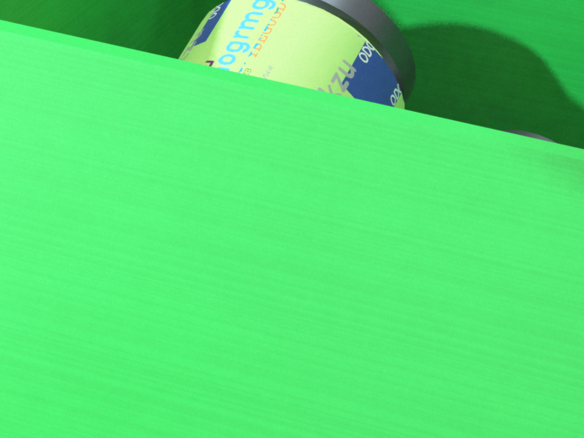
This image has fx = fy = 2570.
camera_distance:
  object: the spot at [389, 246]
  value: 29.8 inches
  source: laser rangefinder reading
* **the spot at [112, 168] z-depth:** 30.9 inches
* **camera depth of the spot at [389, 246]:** 29.8 inches
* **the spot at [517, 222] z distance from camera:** 28.9 inches
